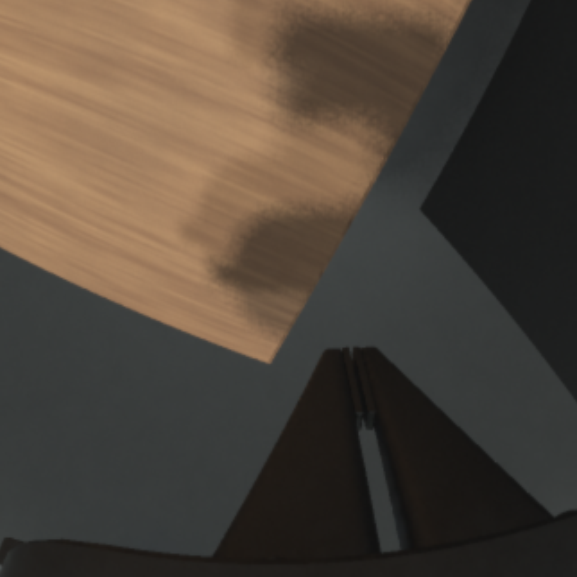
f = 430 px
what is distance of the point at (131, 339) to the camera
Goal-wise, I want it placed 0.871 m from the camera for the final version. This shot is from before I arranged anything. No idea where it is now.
roughly 0.966 m
